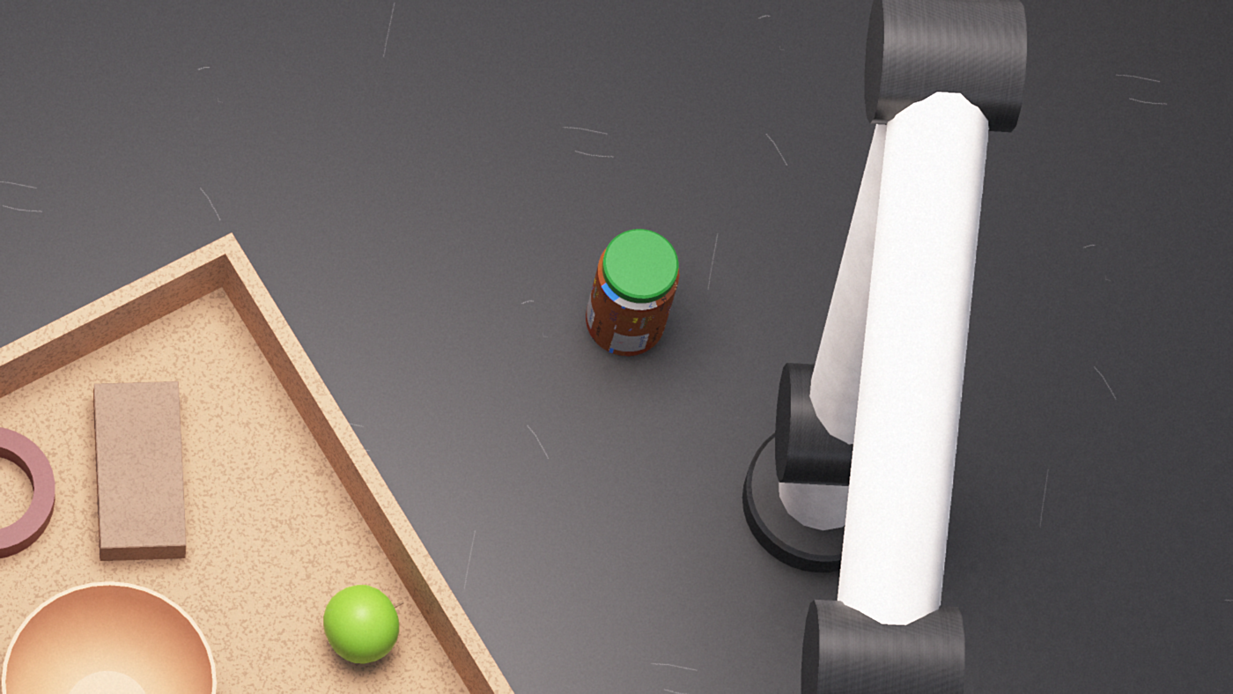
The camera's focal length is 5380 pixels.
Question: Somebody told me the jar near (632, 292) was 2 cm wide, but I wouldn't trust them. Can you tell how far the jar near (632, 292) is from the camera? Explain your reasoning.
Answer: Physical size ≈ 6.8 cm
Edges: (594, 282), (671, 302)
Size in pixels = √((671 − 594)² + (302 − 282)²) = 80 px
Depth = focal length × physical size / size in pixels = 5380 × 6.8 / 80 = 457.3 cm
